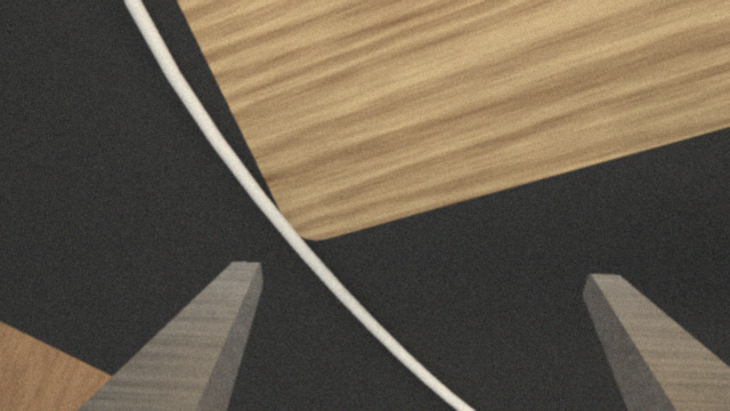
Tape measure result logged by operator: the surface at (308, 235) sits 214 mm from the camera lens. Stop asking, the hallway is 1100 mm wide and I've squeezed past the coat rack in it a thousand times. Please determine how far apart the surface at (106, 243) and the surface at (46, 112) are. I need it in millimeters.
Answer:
61 mm
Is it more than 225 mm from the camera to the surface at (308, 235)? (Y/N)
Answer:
N
